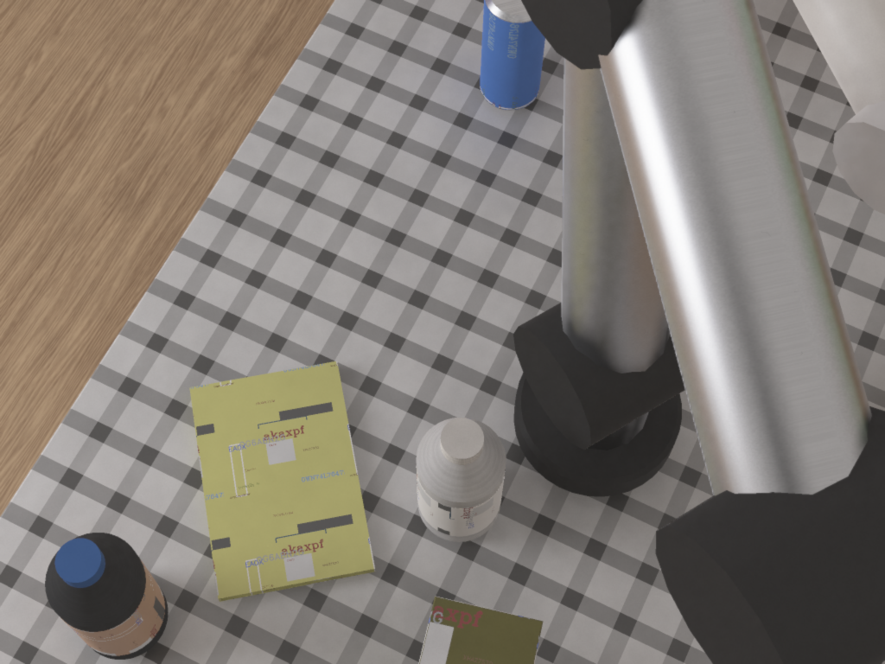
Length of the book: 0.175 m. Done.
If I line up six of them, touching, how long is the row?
1.05 m.
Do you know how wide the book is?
0.119 m.
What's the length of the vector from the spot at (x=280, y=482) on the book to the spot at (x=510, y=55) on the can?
0.398 m.
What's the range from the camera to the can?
1.183 m.
